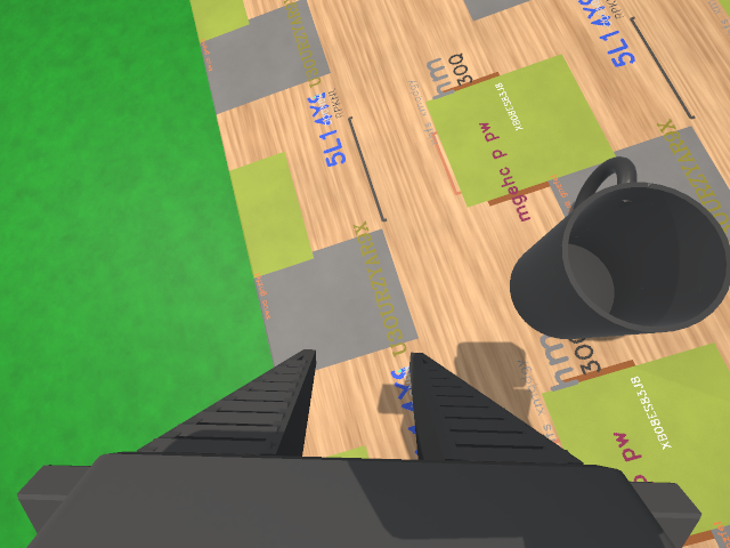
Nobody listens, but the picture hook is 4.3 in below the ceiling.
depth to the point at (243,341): 39 in
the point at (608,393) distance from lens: 10.9 in
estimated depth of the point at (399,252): 12.6 in
